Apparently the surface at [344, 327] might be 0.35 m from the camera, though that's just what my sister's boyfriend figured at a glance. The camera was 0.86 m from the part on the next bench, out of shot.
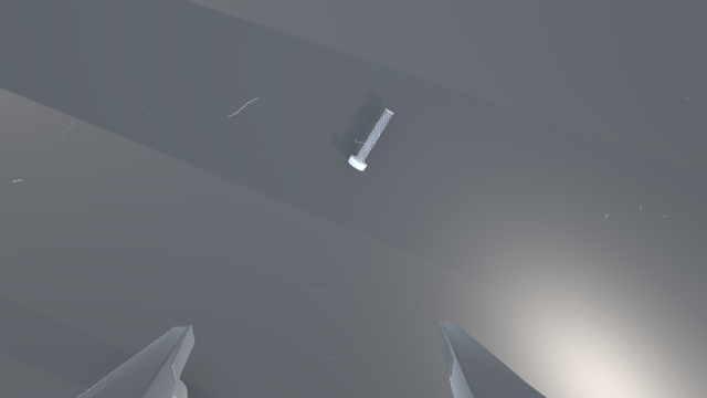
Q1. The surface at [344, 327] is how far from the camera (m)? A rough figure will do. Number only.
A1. 0.32

